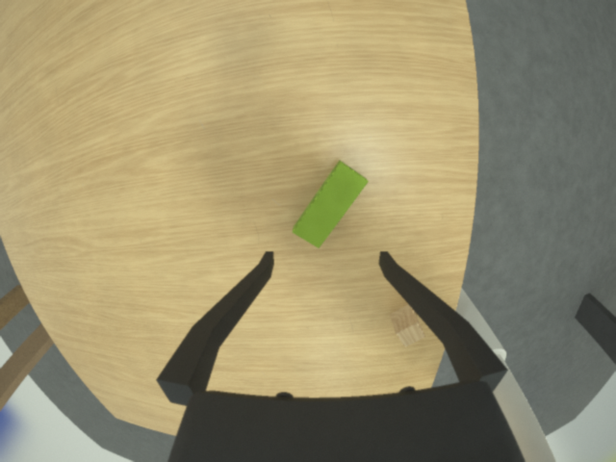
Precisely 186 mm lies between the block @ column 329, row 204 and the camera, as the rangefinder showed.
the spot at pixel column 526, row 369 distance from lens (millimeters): 979
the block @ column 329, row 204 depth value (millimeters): 186
